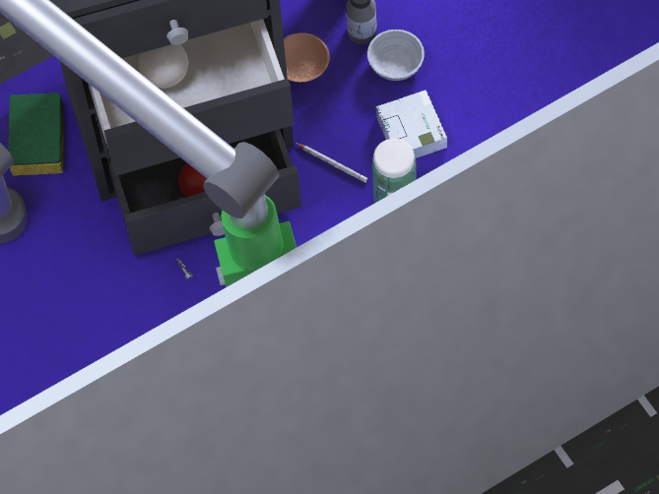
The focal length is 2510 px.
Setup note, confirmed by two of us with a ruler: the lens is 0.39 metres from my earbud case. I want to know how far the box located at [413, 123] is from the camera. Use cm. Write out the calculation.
Actual span: about 8.2 cm
Endpoints: (385, 138), (437, 116)
Apparent span = sqrt((437 - 385)^2 + (138 - 116)^2) = 56 px
Depth = focal length * actual span / apparent span = 2510 * 8.2 / 56 = 367.5 cm
